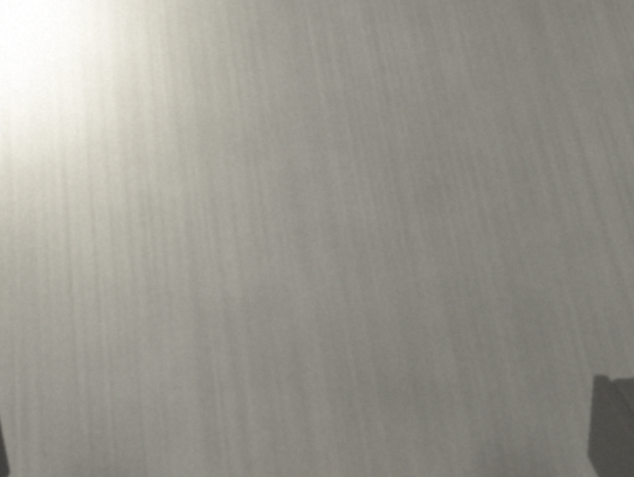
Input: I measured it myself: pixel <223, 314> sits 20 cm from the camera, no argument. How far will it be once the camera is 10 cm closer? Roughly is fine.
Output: Going by the figure you gave, it's 10 cm.
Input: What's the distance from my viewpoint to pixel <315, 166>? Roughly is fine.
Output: 21 cm.
